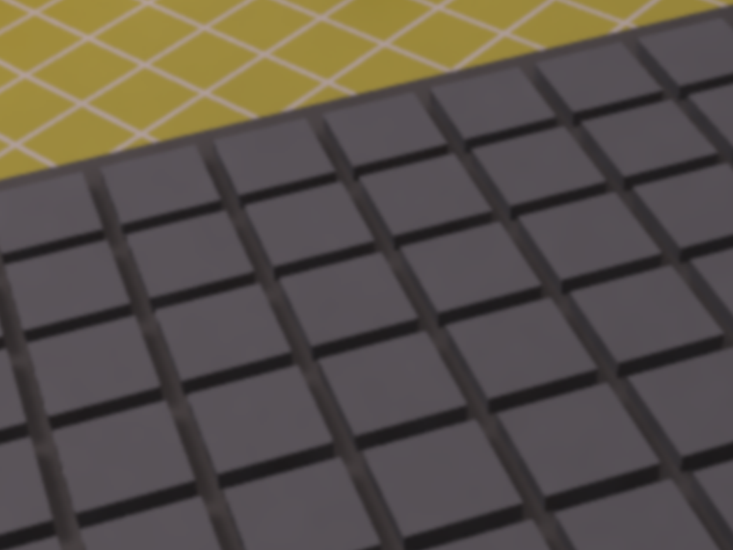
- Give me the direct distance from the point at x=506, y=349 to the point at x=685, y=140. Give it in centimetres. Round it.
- The point at x=506, y=349 and the point at x=685, y=140 are 6 centimetres apart.
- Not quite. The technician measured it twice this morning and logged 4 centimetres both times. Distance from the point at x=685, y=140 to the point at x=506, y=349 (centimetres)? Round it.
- The distance from the point at x=506, y=349 to the point at x=685, y=140 is 4 centimetres.
